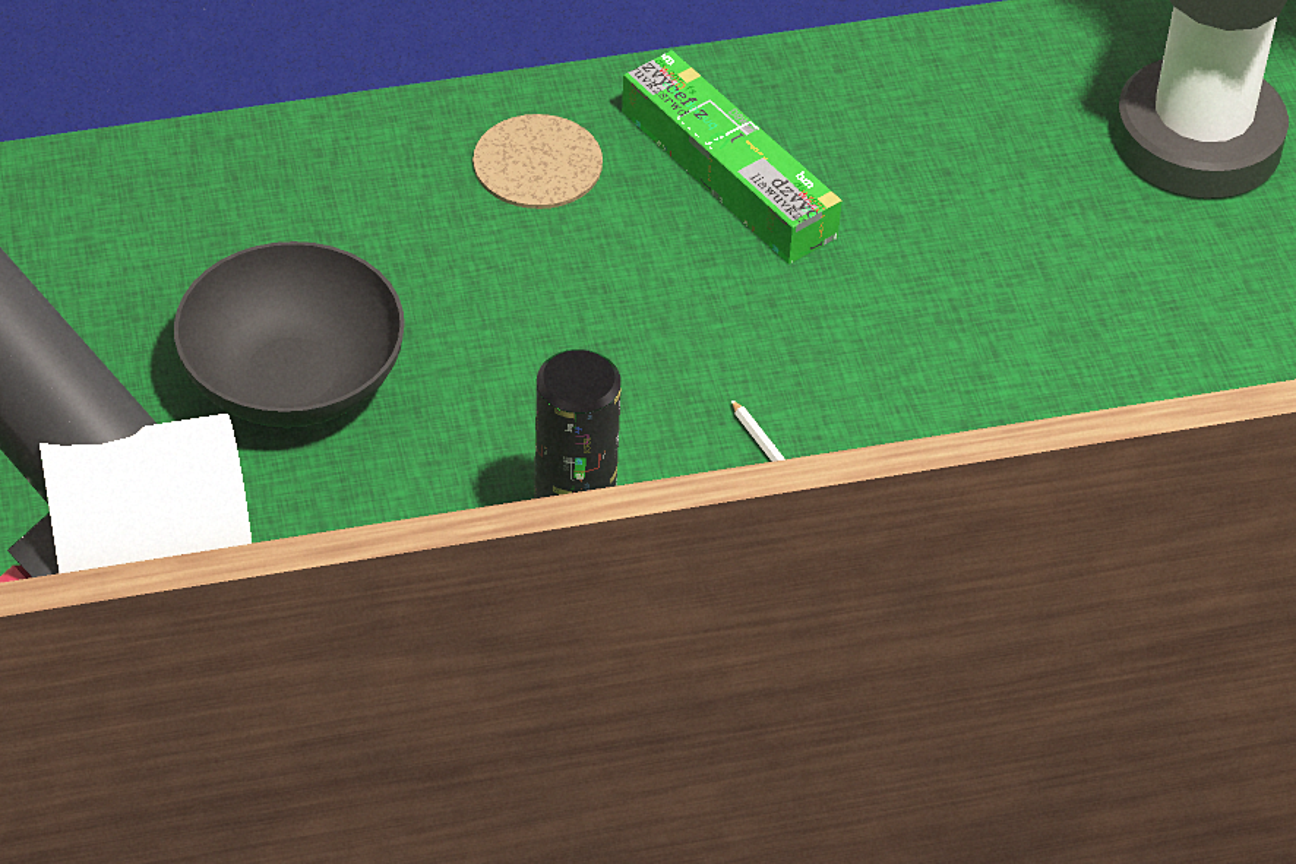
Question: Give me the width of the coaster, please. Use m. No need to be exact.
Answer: Looks like 0.1 metres.

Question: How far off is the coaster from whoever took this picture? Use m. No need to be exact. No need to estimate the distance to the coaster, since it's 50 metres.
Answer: 50 metres can't be right. It looks like about 2.4 metres.

